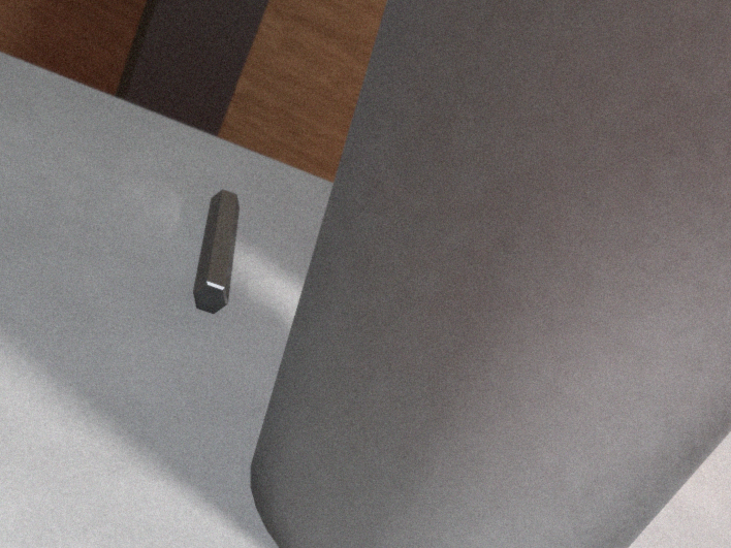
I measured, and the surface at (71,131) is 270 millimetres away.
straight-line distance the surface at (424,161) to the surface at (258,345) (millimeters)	92
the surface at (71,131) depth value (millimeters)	270
